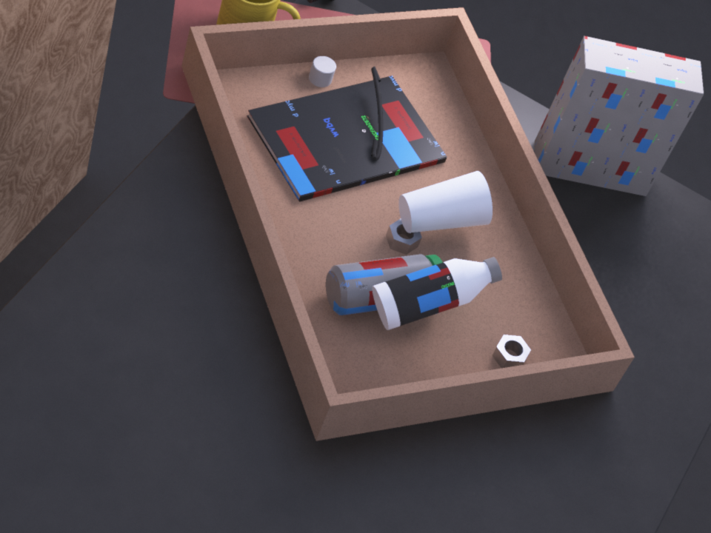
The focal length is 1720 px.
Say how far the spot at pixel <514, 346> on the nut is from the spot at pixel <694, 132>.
About 1.51 m

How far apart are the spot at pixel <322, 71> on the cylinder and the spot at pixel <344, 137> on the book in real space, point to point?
About 0.1 m

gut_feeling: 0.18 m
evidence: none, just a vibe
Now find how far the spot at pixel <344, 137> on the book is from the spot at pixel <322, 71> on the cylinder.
About 0.1 m

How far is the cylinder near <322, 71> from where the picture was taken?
About 2.33 m

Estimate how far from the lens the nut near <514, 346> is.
About 2.14 m

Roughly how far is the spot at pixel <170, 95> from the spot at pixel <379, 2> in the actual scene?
About 1.33 m

